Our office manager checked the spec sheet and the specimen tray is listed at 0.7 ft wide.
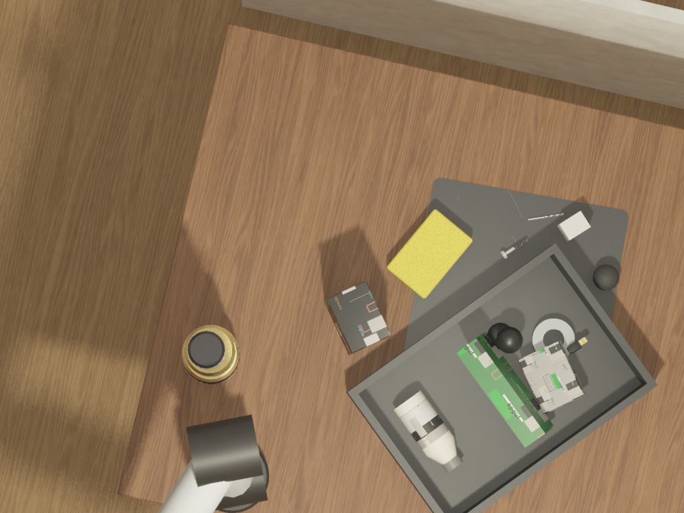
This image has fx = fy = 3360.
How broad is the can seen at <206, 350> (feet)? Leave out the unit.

0.2

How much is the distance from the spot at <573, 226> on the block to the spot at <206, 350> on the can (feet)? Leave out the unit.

2.1

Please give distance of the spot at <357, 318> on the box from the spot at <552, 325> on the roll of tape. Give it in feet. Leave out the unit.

1.1

